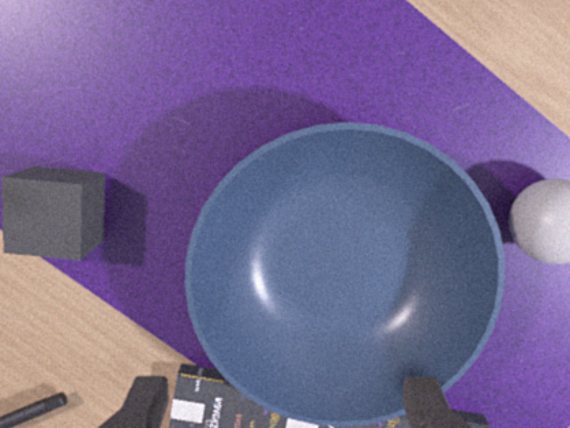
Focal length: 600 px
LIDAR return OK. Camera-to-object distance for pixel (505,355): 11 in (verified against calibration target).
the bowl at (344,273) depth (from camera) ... 10.5 in
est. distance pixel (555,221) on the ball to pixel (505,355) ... 3.1 in
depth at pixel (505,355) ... 11 in
